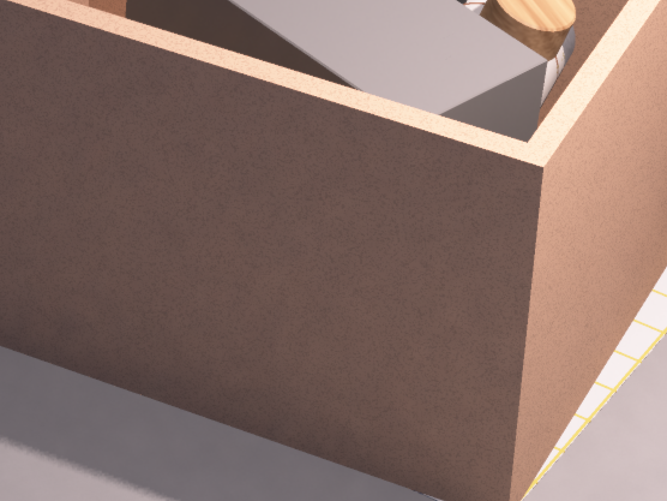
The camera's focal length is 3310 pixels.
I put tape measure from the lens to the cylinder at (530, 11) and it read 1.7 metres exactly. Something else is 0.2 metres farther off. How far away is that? 1.9 metres.
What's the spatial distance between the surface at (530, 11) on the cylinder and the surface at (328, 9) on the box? 0.12 metres.
